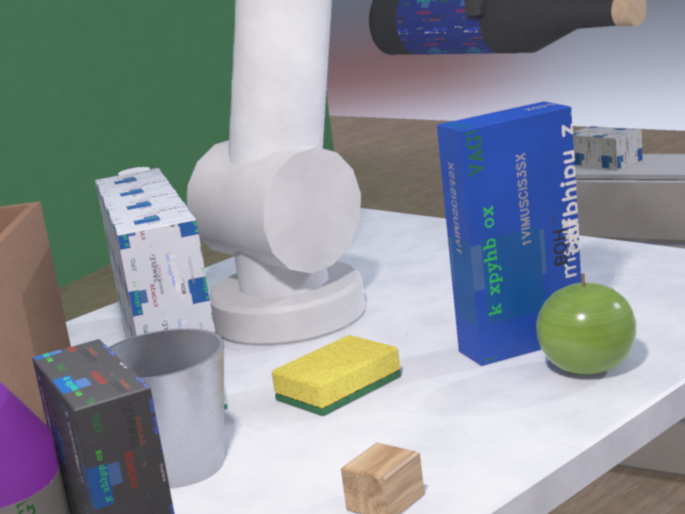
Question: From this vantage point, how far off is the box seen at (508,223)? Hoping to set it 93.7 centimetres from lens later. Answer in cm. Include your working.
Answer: True size: about 10.0 cm
Opposite edges: (448, 239), (577, 227)
Size in pixels = sqrt((577 - 448)^2 + (239 - 227)^2) = 130 px
Focal length: about 1150 px
Distance = focal length * true size / size in pixels = 1150 * 10.0 / 130 = 88.5 cm
